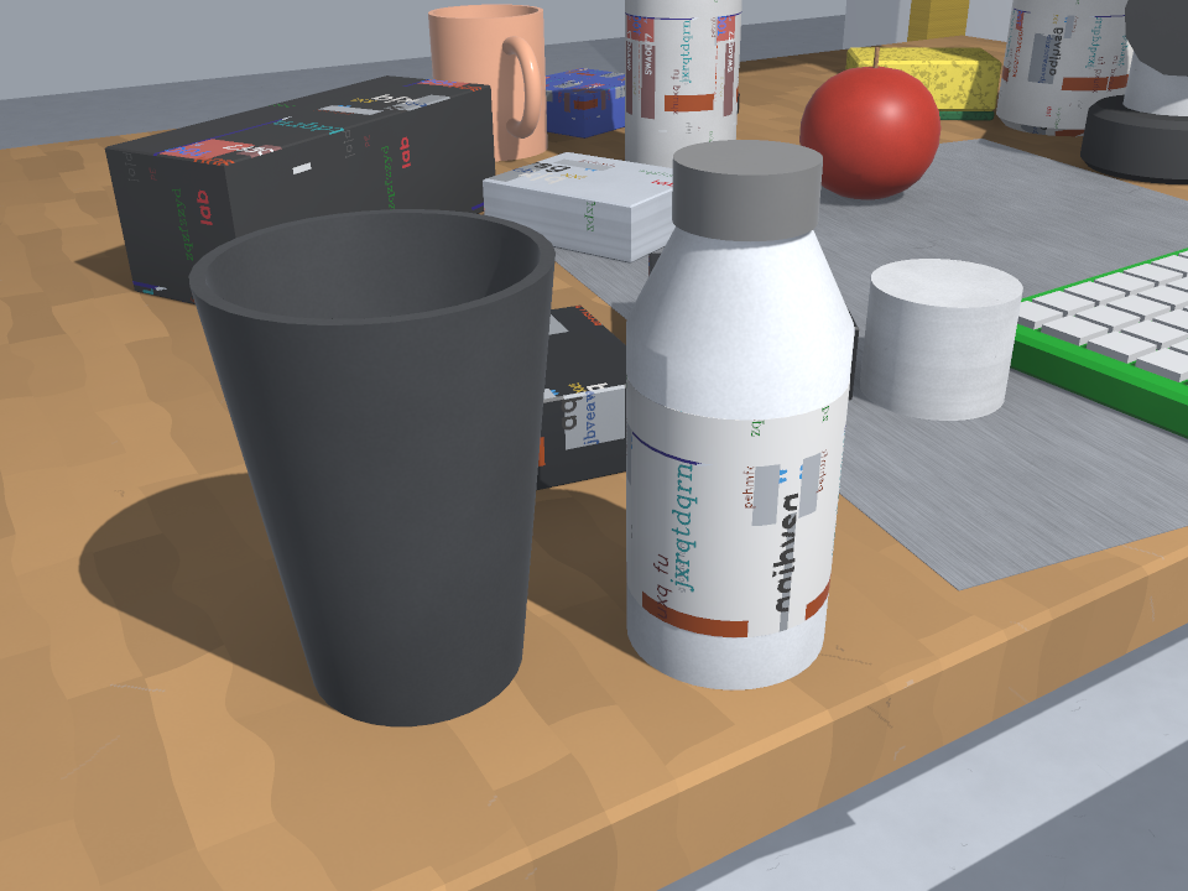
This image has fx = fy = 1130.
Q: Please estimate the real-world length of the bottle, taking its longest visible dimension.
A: About 12.1 cm.
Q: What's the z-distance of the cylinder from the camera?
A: About 36.9 cm.
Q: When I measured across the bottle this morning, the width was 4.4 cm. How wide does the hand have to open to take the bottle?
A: 4.4 cm.
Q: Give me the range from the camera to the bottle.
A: About 21.7 cm.
